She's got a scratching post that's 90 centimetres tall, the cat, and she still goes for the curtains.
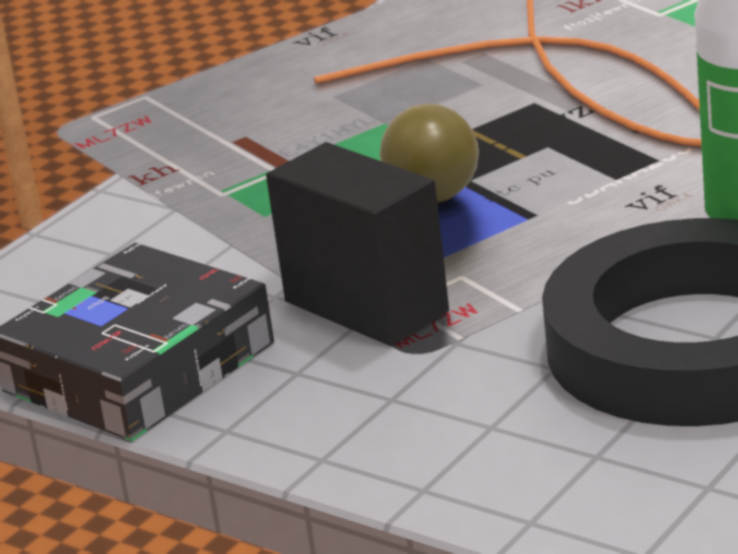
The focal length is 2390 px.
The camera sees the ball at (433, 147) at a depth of 102 centimetres.
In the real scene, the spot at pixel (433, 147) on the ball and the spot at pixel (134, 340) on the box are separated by 18 centimetres, point to point.
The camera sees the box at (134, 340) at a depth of 91 centimetres.
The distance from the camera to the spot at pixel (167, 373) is 91 centimetres.
